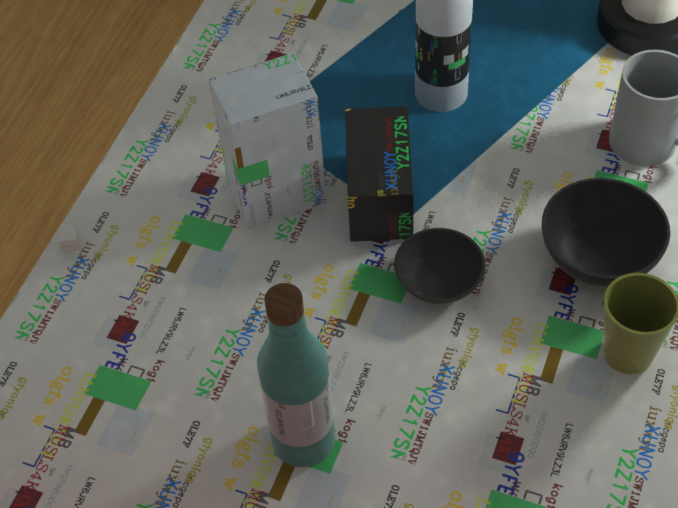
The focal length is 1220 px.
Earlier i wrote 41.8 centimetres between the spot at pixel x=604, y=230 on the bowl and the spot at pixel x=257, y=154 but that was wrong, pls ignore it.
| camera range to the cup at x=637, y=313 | 116.9 centimetres |
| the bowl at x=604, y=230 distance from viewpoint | 126.6 centimetres |
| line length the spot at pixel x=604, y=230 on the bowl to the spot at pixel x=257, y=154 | 36.8 centimetres |
